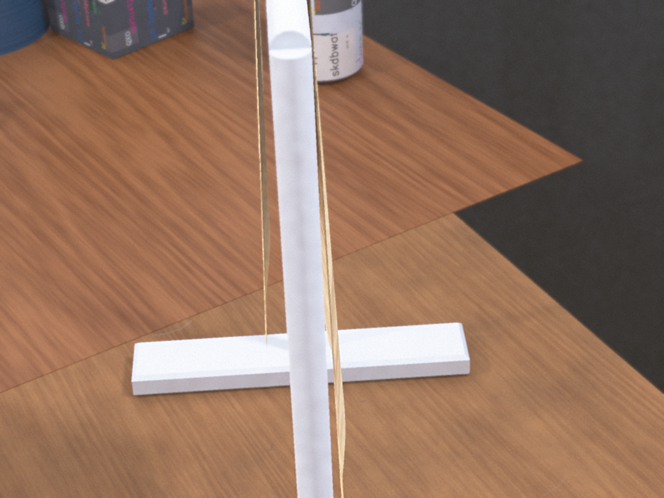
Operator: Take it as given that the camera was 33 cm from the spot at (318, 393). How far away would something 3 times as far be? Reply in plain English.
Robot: That comes to 99 cm.
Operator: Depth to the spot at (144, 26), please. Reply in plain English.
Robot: That's 110.2 cm.
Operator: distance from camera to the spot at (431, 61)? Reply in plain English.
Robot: 165.5 cm from the camera.
